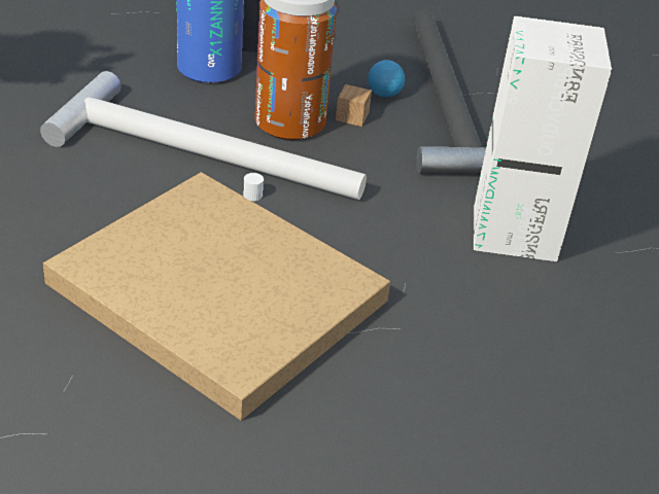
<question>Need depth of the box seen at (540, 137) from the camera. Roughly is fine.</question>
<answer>88cm</answer>
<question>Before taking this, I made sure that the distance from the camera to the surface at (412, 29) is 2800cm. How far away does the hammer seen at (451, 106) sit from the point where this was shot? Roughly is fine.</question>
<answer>111cm</answer>
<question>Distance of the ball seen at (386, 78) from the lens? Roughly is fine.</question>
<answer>113cm</answer>
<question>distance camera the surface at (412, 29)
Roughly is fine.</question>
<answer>That 2800cm doesn't fit this picture. I'd estimate 129cm.</answer>
